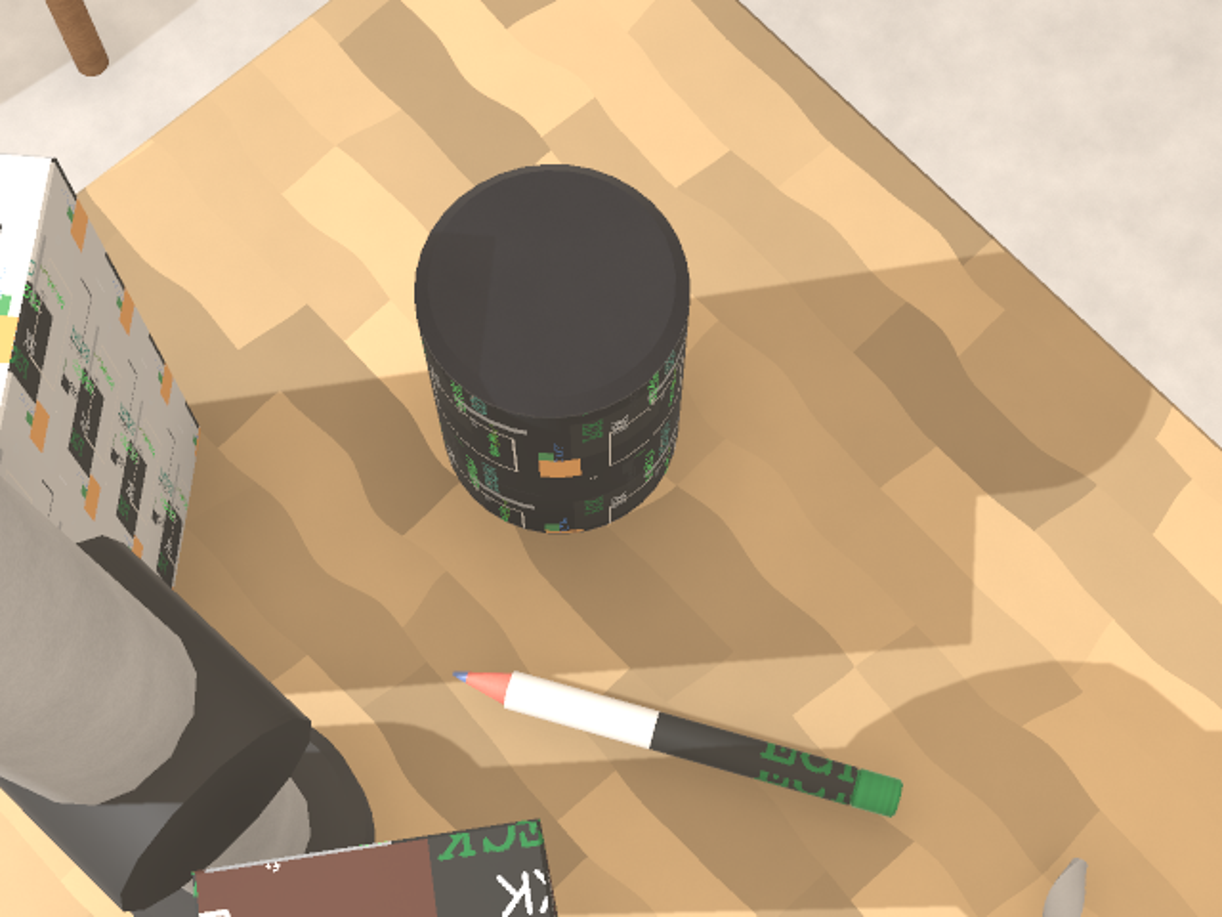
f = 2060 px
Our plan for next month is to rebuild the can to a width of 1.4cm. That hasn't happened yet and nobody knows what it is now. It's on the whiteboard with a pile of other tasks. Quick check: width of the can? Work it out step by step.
Distance ≈ 55.1 cm
Endpoints: (422, 341), (684, 356)
Apparent size = √((684 − 422)² + (356 − 341)²) = 262 px
Actual size = distance × apparent size ÷ focal length = 55.1 × 262 ÷ 2060 = 7.0 cm
